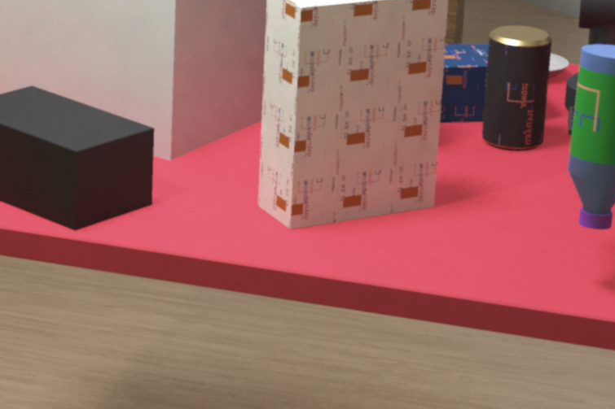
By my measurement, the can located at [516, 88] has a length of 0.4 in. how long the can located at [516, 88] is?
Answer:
I think there's been a mix-up: it looks like 0.4 feet, not 0.4 in.
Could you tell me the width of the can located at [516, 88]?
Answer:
0.2 feet
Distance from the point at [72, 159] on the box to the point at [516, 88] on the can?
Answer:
1.7 feet
